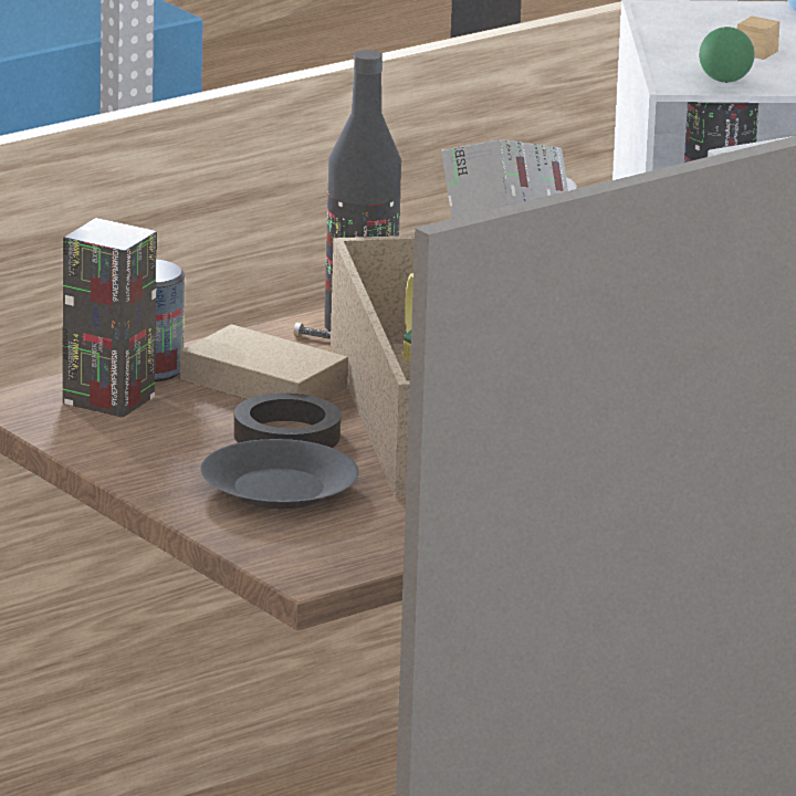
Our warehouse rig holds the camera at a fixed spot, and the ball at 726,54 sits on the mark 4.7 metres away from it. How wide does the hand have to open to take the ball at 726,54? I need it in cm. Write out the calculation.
Depth ≈ 470.0 cm (your figure)
Opposite edges: (707, 35), (746, 73)
Apparent span = sqrt((746 - 707)^2 + (73 - 35)^2) = 54 px
Focal length ≈ 5160 px
True span = depth * apparent span / focal length = 470.0 * 54 / 5160 = 4.9 cm
